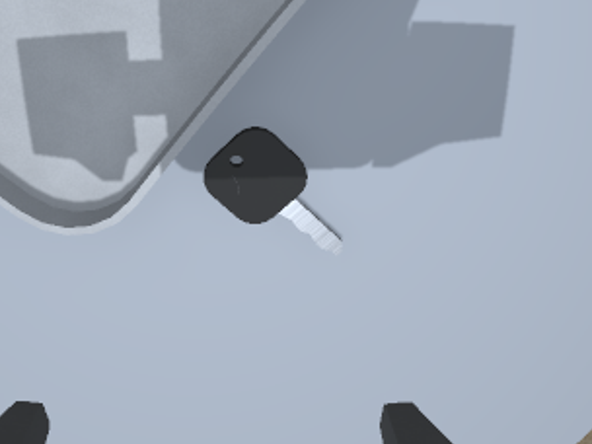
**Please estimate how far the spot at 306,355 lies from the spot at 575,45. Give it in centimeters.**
Roughly 14.9 cm

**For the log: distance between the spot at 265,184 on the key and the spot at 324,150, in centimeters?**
Roughly 2.1 cm

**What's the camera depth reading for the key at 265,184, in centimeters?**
Roughly 16.7 cm

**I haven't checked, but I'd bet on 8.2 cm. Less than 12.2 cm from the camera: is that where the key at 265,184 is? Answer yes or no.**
No

